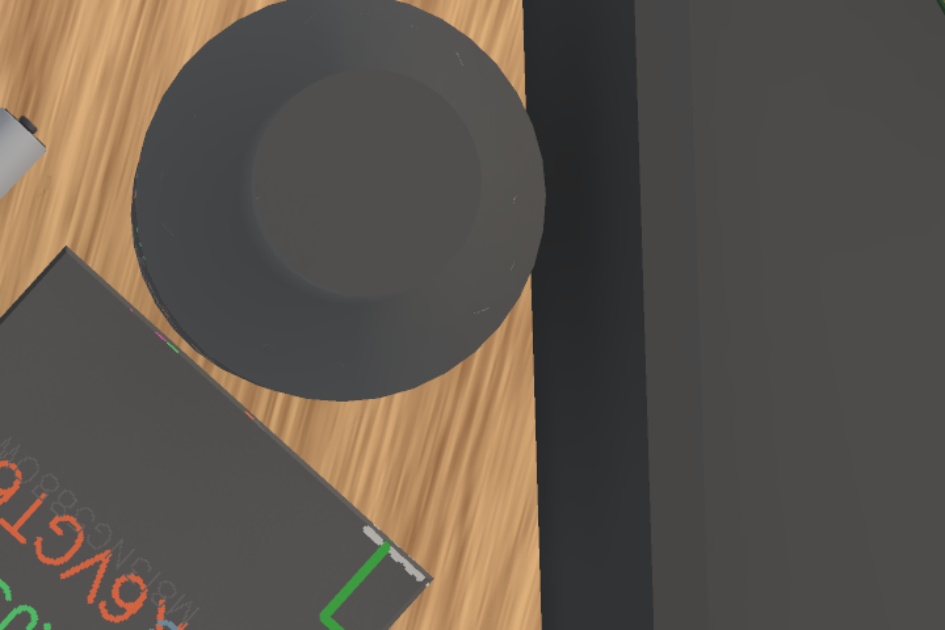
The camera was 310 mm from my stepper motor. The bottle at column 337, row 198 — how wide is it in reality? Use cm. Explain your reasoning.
Depth ≈ 93.8 cm
Edge pixels: (143, 145), (537, 248)
Size in the image = √((537 - 143)² + (248 - 145)²) = 407 px
Focal length ≈ 6440 px
True size = depth · size in the image / focal length = 93.8 · 407 / 6440 = 5.9 cm
